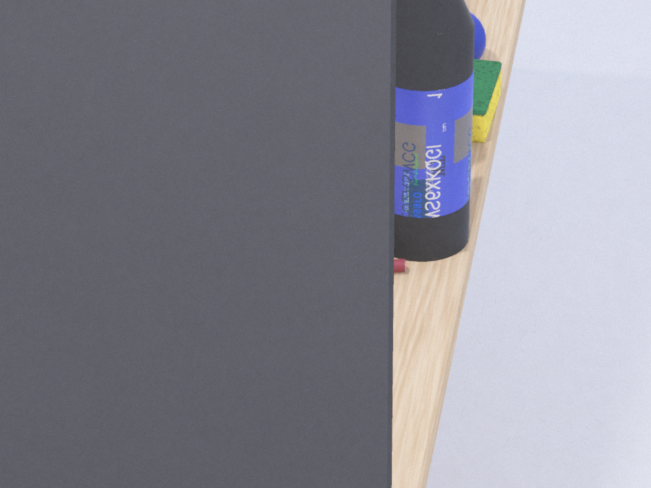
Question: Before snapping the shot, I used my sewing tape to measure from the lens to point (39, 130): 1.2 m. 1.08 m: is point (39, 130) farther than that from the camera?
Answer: yep

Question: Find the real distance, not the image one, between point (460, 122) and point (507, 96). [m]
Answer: about 1.48 m

